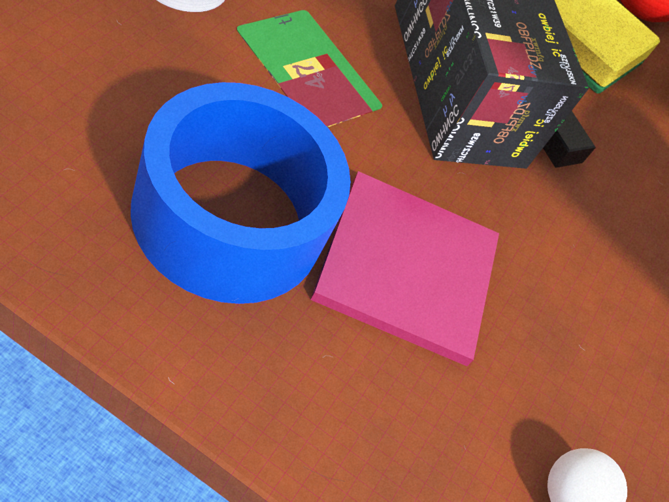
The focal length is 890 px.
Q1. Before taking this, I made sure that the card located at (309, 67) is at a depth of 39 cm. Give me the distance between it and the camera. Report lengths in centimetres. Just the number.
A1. 39

